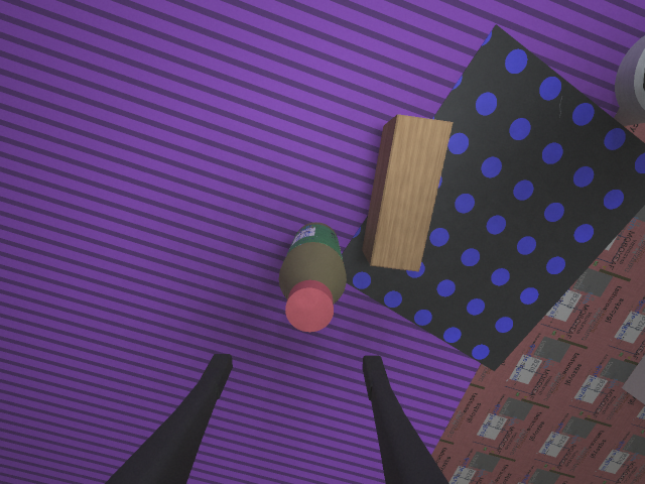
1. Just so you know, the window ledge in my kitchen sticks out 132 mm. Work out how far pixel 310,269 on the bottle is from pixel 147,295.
271 mm
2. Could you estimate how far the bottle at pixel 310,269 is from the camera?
194 mm
